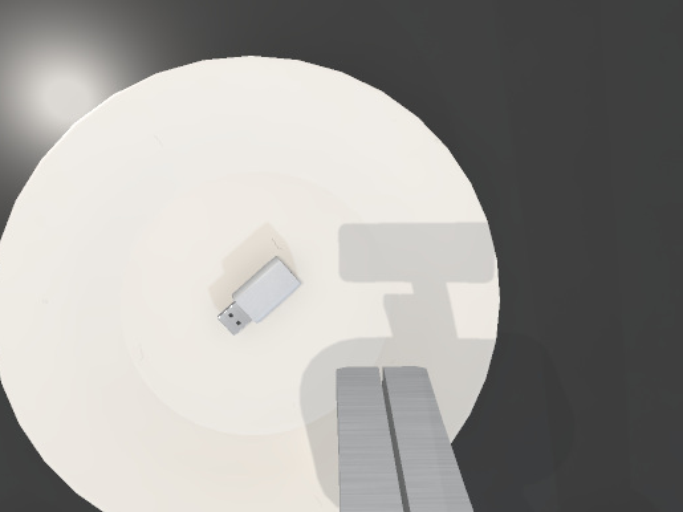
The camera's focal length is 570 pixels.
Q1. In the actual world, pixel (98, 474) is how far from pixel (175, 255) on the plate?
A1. 10.7 cm

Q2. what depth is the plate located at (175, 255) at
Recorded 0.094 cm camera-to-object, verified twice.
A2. I think there's been a mix-up: it looks like 27 cm, not 0.094 cm.

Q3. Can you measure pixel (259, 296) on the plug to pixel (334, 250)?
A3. 4.4 cm

